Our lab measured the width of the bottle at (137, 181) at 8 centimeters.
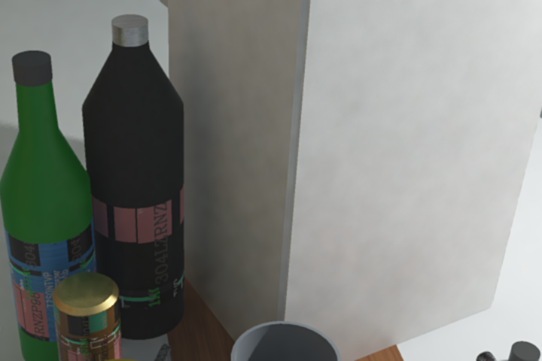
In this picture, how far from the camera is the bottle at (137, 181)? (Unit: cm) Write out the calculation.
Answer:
Actual size = 8.0 cm (given)
Endpoints: (89, 177), (183, 176)
Size in pixels = sqrt((183 - 89)^2 + (177 - 176)^2) = 94 px
Focal length: about 870 px
Depth = focal length * actual size / size in pixels = 870 * 8.0 / 94 = 74.0 cm
